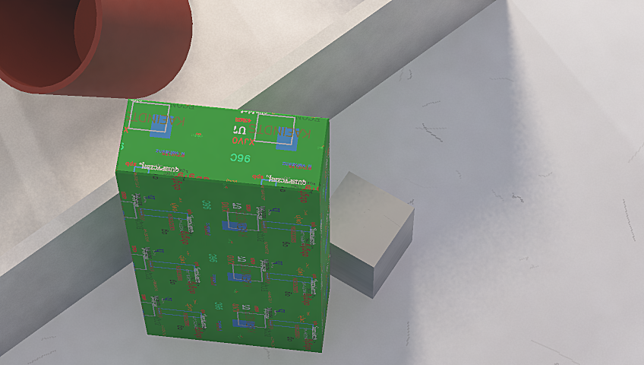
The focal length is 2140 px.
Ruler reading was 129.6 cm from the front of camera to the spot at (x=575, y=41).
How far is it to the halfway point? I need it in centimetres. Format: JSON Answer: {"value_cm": 64.8}
